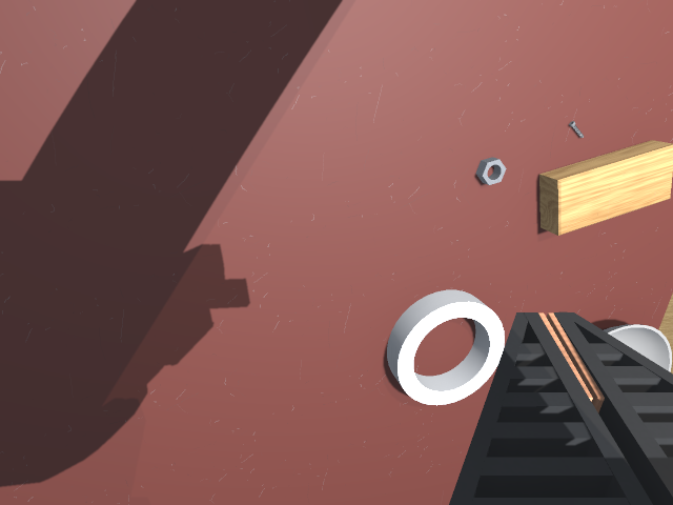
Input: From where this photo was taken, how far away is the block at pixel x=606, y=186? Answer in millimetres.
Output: 417 mm
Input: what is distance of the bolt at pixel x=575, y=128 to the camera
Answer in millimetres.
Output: 414 mm
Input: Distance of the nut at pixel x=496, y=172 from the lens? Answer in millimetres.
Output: 405 mm
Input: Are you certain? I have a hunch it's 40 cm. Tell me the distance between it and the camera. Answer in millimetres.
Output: 405 mm
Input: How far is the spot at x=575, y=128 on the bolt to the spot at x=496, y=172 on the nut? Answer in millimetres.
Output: 80 mm
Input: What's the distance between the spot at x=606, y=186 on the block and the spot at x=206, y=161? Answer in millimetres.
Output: 329 mm
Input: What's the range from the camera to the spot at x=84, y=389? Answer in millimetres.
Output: 374 mm
